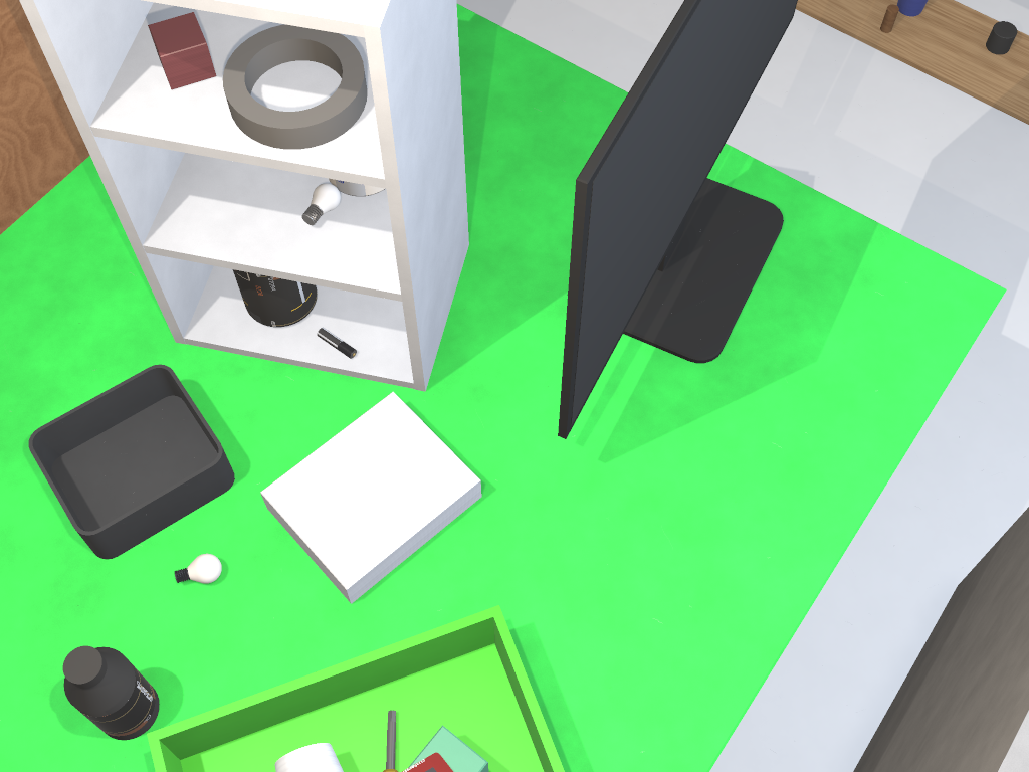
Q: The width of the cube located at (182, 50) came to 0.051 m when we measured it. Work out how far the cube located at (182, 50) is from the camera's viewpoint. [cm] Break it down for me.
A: Real span ≈ 5.1 cm (given)
Edge pixels: (160, 58), (206, 42)
Apparent span = √((206 - 160)² + (58 - 42)²) = 49 px
Focal length ≈ 1230 px
Depth = focal length × real span / apparent span = 1230 × 5.1 / 49 = 128.0 cm
